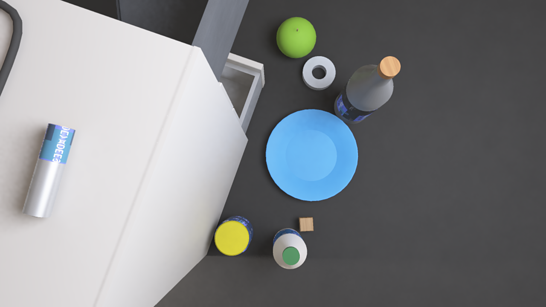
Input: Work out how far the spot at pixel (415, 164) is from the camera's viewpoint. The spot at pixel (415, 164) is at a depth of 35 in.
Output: No need to estimate: it's 35 in.
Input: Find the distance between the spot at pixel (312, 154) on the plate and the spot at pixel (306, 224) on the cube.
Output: I get 5.8 in.
